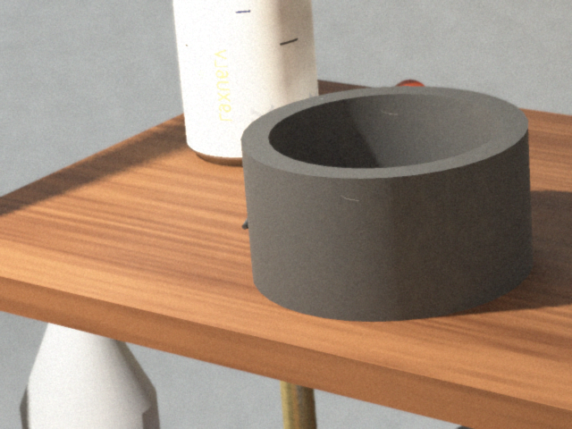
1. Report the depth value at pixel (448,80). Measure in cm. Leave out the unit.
448.7
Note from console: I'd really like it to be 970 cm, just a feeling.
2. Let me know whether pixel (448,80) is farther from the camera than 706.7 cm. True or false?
False
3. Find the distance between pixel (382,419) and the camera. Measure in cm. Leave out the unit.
298.2
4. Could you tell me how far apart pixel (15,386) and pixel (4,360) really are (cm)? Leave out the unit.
10.5
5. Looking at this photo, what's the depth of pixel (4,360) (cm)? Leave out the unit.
327.7
